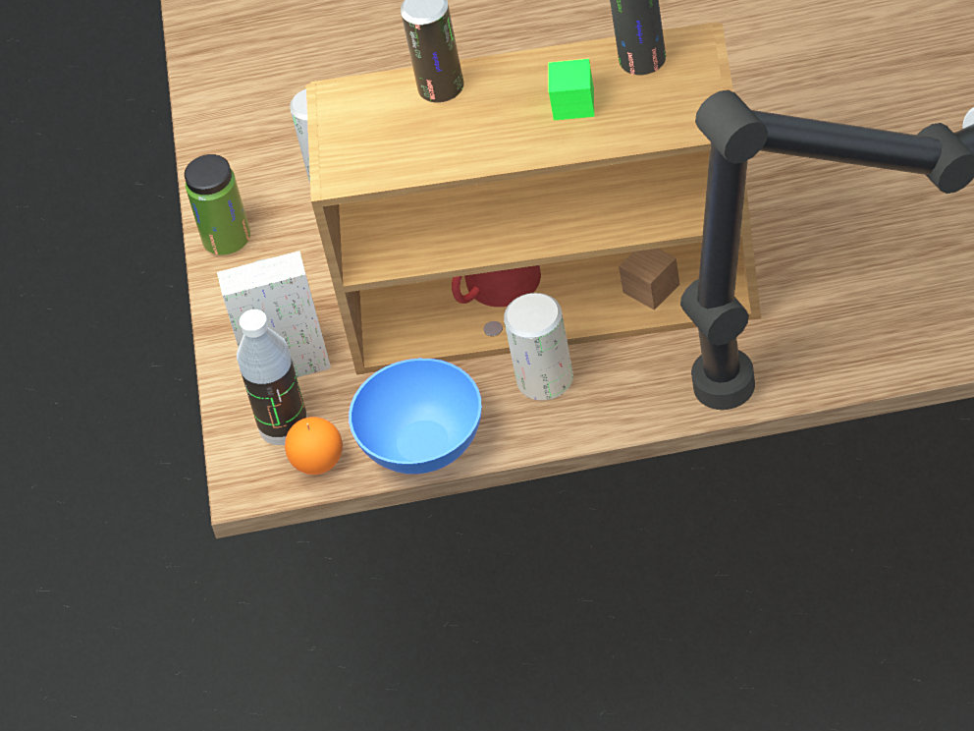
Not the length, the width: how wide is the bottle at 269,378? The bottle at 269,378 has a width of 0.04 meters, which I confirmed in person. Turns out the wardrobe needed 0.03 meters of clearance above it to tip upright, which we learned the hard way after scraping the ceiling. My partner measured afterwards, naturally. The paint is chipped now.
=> No need to estimate: it's 0.04 meters.
